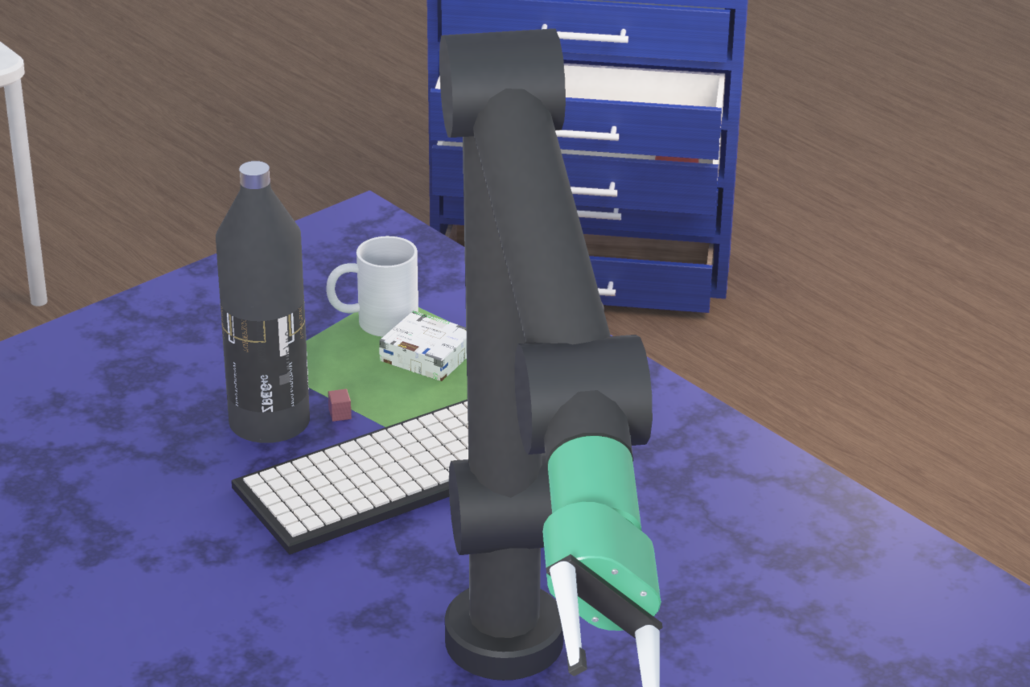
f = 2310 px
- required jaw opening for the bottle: 0.09 m.
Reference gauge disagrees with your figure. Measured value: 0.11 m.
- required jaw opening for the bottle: 0.11 m.
